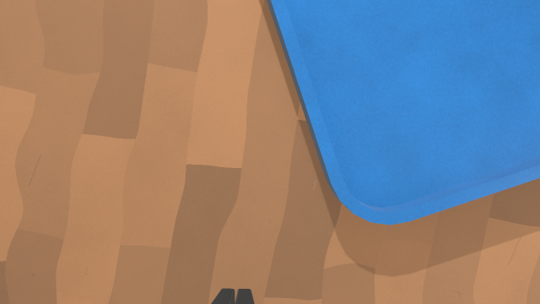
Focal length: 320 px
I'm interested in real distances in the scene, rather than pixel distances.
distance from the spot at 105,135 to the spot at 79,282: 5.8 centimeters
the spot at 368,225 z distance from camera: 12.4 centimeters
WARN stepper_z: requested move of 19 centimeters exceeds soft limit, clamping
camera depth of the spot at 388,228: 12.4 centimeters
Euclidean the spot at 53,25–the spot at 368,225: 14 centimeters
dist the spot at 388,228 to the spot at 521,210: 5.2 centimeters
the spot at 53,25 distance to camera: 11.9 centimeters
